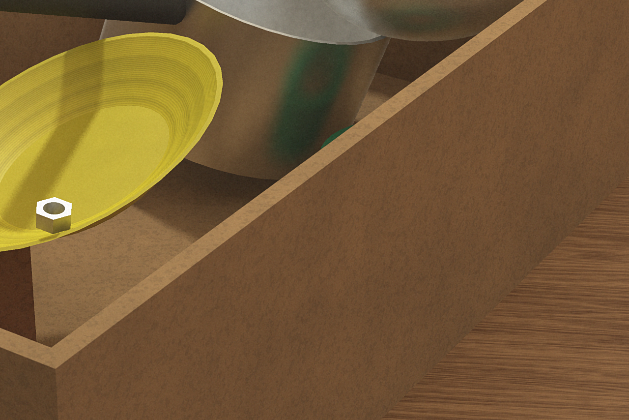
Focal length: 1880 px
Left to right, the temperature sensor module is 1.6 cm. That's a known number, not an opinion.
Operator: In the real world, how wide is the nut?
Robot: 1.6 cm.
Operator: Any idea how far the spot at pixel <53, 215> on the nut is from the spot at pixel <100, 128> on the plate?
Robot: 10.6 cm.
